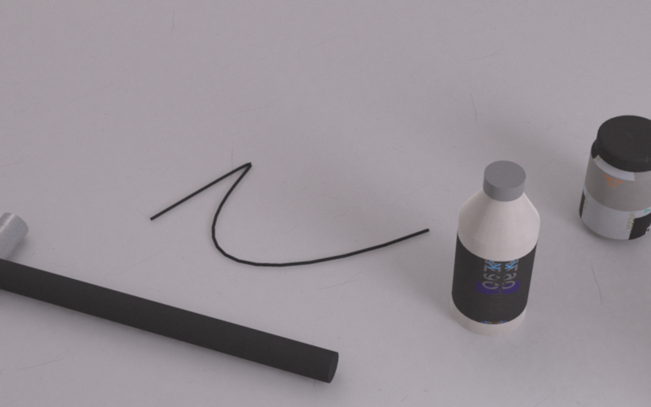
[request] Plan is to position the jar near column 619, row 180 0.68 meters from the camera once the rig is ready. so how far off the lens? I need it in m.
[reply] It's 0.89 meters away.
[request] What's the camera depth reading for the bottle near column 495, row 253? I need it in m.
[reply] Maybe 0.8 meters.
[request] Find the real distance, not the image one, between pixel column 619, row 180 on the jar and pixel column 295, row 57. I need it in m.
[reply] My estimate is 0.39 meters.
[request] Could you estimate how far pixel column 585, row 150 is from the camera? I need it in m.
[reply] Pixel column 585, row 150 sits about 1.02 meters away.
